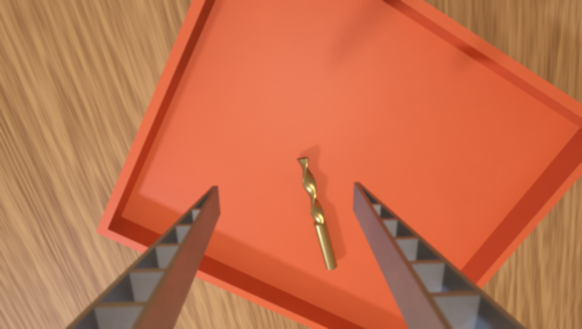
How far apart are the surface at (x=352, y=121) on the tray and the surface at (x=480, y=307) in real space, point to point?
approx. 138 millimetres

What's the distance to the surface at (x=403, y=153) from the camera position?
approx. 208 millimetres

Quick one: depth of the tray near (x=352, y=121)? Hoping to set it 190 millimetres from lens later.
approx. 202 millimetres

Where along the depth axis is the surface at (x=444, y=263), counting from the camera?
approx. 91 millimetres

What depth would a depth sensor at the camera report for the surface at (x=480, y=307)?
approx. 78 millimetres

